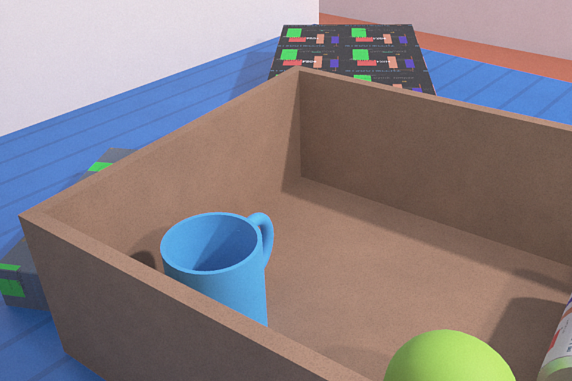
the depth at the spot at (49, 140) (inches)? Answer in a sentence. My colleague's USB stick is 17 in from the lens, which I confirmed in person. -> The scene depth at the spot at (49, 140) is 27.4 in.
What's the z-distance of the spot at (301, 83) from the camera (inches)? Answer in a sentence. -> The distance between the lens and the spot at (301, 83) is 21.5 in.
